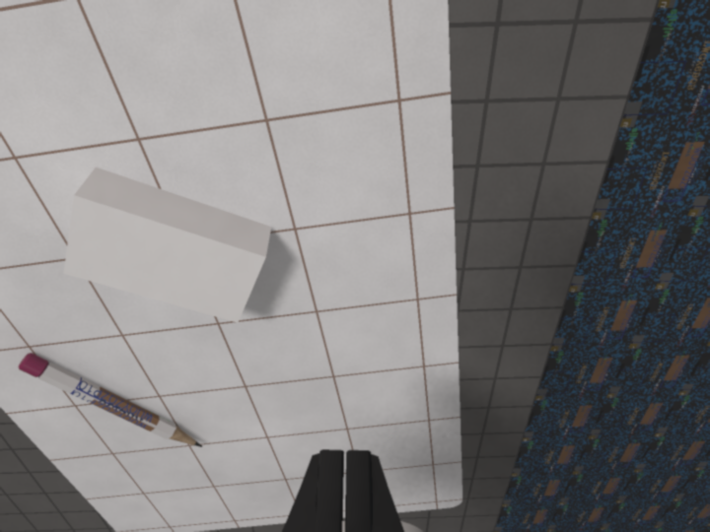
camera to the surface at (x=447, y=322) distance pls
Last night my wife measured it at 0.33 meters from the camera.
0.33 meters
